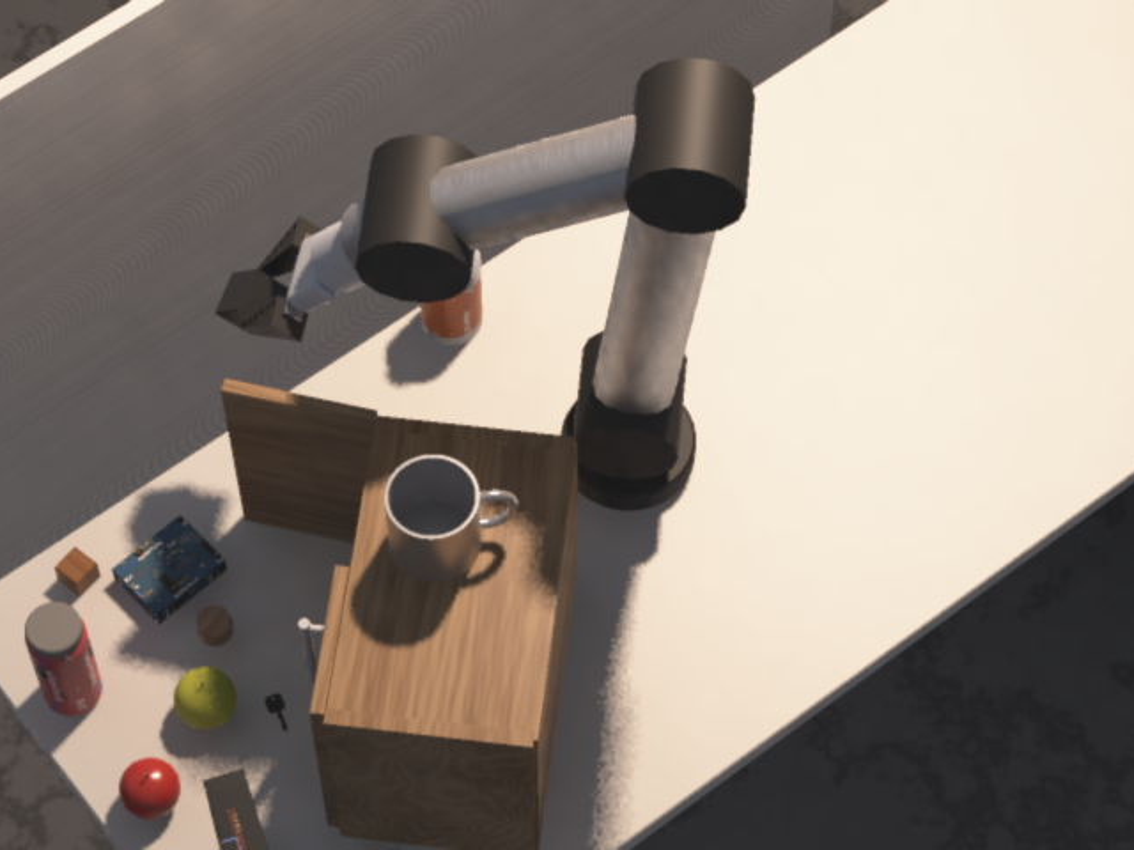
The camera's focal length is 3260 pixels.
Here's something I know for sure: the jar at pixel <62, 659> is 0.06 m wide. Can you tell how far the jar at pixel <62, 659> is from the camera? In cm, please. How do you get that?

Real span: about 6.0 cm (your figure)
Opposite edges: (34, 668), (91, 649)
Span in the image = sqrt((91 - 34)^2 + (668 - 649)^2) = 60 px
Distance = focal length * real span / span in the image = 3260 * 6.0 / 60 = 326.0 cm
